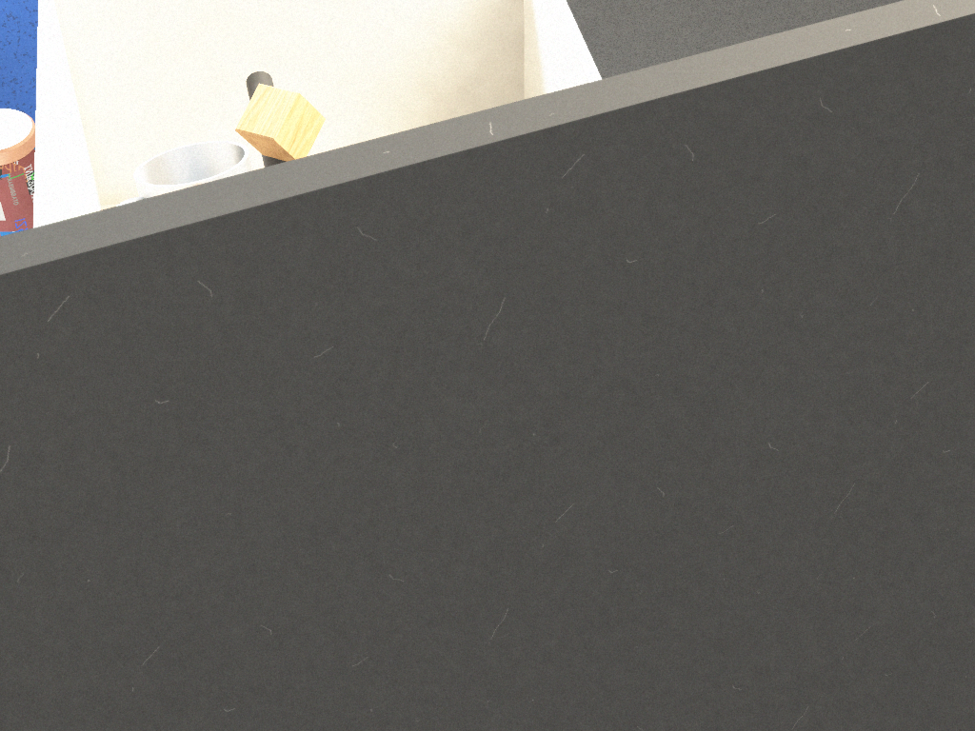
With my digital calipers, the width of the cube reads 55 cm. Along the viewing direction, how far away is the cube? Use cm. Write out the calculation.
55 cm can't be right, so I'll go by the picture.
Physical size ≈ 5.5 cm
Edges: (248, 106), (314, 140)
Size in the image = √((314 - 248)² + (140 - 106)²) = 74 px
Focal length ≈ 1590 px
Distance from the camera = focal length · physical size / size in the image = 1590 · 5.5 / 74 = 118.2 cm
